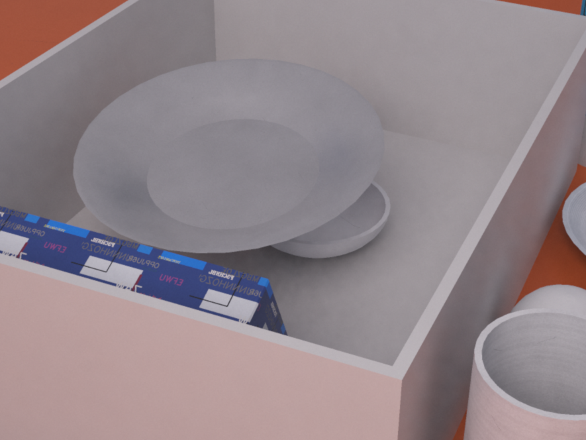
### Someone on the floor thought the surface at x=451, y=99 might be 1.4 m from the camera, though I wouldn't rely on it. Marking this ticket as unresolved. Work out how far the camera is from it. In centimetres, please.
79.9 cm

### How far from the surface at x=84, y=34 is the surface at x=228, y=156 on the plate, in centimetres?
12.4 cm

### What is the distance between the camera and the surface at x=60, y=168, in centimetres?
70.5 cm

